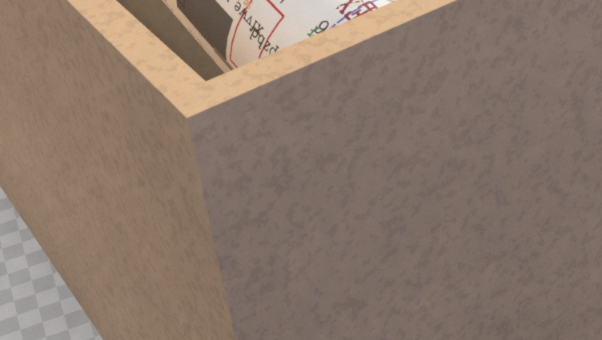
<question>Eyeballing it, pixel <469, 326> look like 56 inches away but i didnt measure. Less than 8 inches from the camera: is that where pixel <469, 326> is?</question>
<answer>No.</answer>
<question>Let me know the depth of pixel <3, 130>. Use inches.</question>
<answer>14.8 inches.</answer>
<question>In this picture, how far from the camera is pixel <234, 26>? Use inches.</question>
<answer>10.7 inches.</answer>
